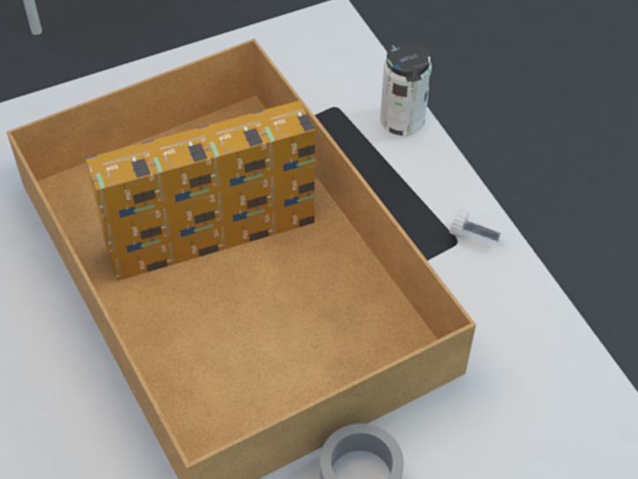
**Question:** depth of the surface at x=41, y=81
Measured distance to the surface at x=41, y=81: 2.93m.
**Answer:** 2.93m.

